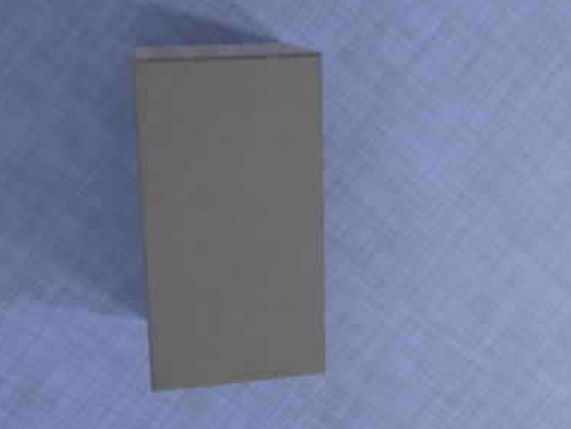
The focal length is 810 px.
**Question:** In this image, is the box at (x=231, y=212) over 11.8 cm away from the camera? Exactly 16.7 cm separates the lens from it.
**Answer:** yes

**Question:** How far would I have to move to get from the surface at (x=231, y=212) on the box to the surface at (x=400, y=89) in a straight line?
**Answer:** Straight line: 6.7 cm.

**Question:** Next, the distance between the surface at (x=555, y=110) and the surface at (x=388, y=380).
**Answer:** Straight line: 8.8 cm.

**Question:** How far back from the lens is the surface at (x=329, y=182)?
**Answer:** 21.3 cm from the camera.

